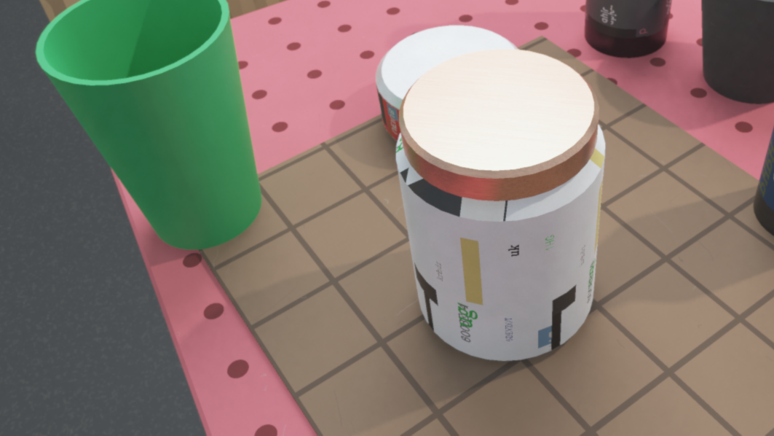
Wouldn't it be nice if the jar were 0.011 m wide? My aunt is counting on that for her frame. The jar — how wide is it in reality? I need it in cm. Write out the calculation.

Depth ≈ 30.7 cm
Endpoints: (401, 196), (599, 212)
Apparent size = √((599 - 401)² + (212 - 196)²) = 199 px
Focal length ≈ 800 px
Physical size = depth × apparent size / focal length = 30.7 × 199 / 800 = 7.6 cm
